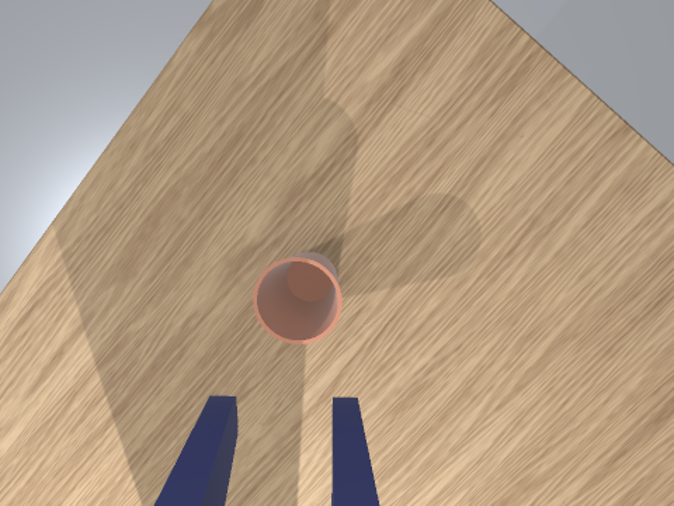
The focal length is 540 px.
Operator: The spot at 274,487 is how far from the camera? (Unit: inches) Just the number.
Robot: 20.3
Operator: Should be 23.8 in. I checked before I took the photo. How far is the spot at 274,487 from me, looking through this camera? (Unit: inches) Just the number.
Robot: 23.8
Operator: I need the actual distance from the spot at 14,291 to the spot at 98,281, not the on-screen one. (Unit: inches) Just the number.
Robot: 3.8
